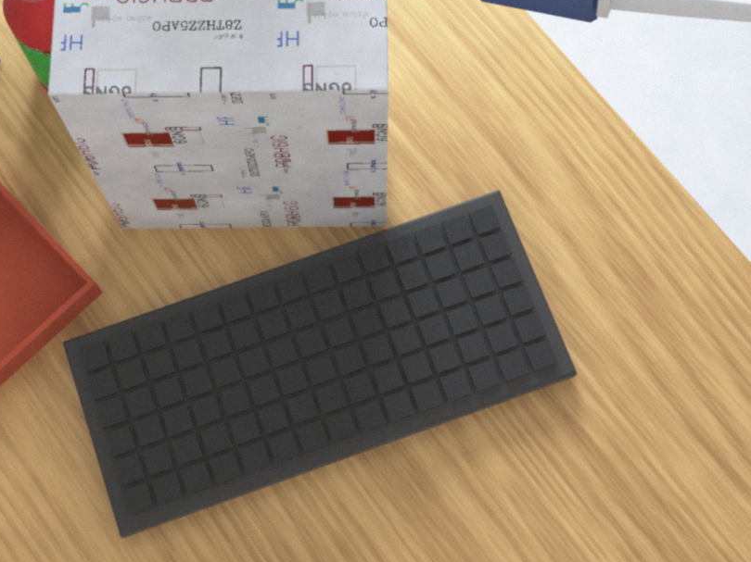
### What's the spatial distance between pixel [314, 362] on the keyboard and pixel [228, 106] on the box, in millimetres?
It's about 219 millimetres.

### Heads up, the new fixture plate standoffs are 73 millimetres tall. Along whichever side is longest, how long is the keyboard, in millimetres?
299 millimetres or so.

